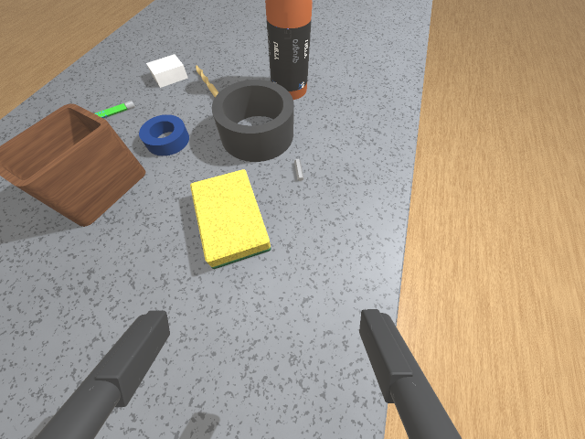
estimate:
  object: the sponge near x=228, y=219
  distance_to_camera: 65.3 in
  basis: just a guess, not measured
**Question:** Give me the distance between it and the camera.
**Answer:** Approximately 10.1 in.

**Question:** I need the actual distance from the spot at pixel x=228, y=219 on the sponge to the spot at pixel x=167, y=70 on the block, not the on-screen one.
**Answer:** Approximately 11.7 in.

